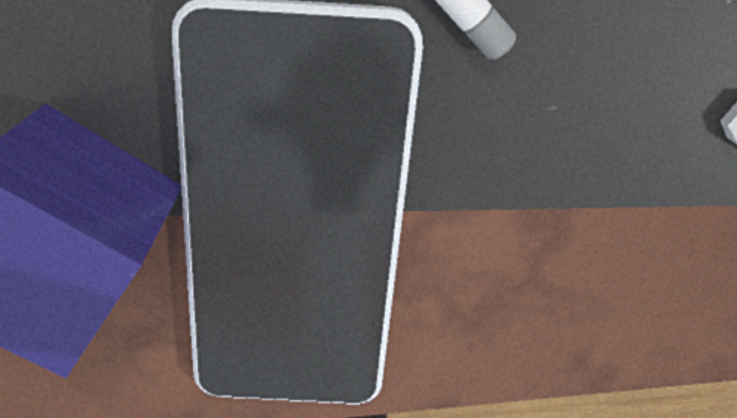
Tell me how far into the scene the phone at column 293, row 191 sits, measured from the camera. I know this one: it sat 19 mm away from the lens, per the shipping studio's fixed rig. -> About 19.3 centimeters, going by the photo. Is 19 mm a typo?
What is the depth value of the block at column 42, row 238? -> 15.4 centimeters
